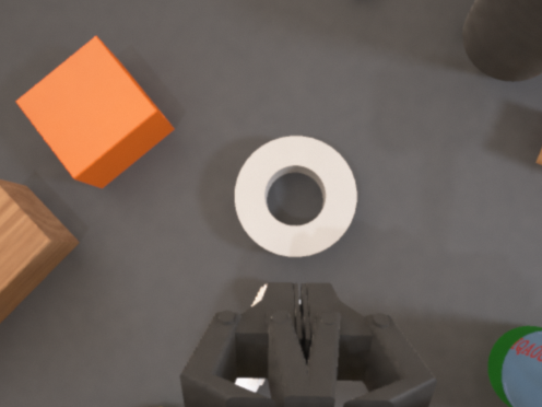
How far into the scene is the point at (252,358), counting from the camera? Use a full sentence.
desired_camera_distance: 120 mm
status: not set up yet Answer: The depth of the point at (252,358) is 121 mm.
